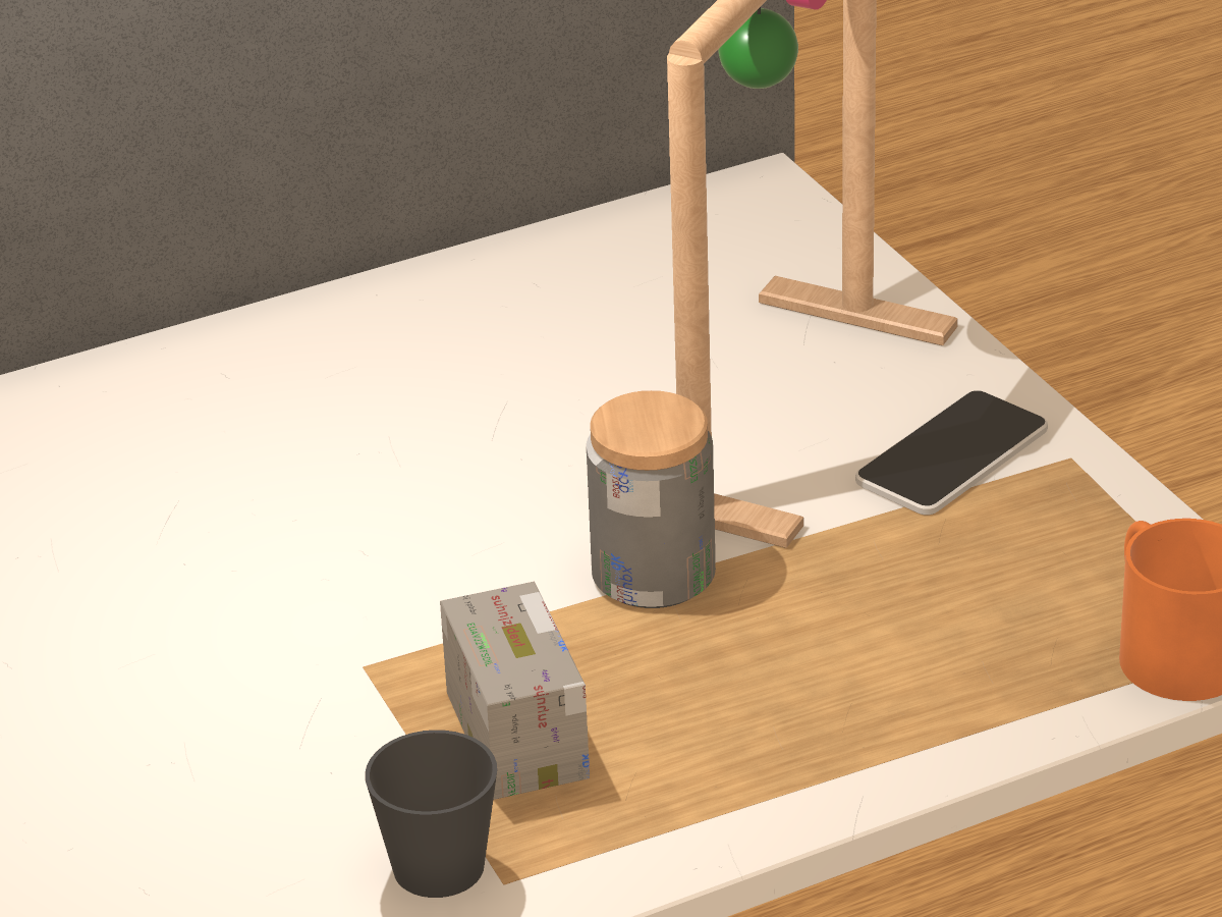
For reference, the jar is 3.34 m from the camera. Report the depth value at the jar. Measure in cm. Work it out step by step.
Distance ≈ 334.0 cm (your figure)
So the depth is 334.0 cm.
